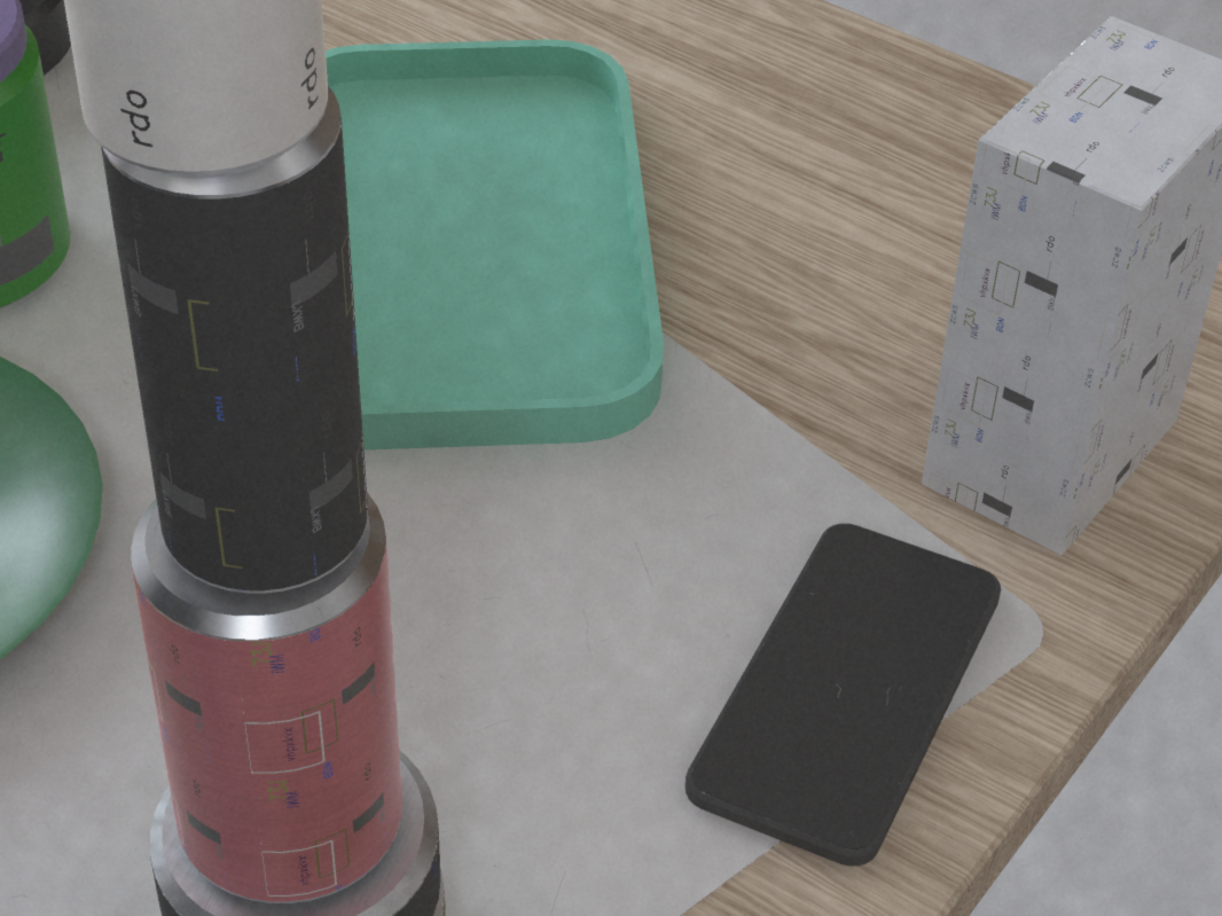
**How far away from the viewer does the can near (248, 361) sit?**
About 53.8 centimeters

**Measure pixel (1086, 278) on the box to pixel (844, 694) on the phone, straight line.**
About 16.3 centimeters

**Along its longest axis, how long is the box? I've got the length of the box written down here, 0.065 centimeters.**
About 18.7 centimeters, going by the photo. Is 0.065 centimeters a typo?

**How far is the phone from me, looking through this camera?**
About 81.3 centimeters

